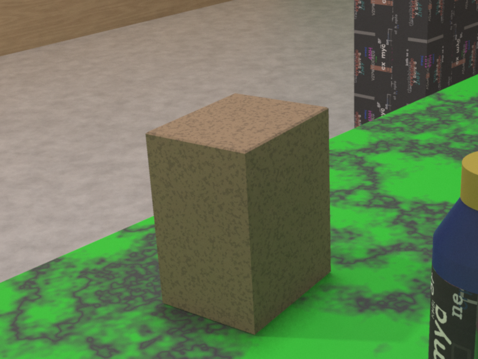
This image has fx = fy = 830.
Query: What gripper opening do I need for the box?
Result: 3.4 in
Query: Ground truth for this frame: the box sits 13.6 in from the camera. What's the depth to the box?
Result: 13.6 in
